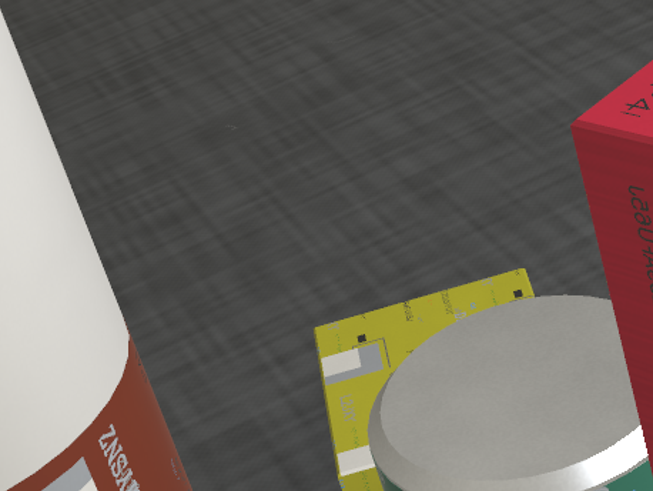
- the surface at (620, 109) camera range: 307 mm
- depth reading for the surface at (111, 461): 393 mm
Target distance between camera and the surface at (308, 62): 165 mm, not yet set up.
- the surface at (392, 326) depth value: 620 mm
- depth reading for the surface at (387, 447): 432 mm
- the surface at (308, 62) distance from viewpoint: 862 mm
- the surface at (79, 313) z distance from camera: 384 mm
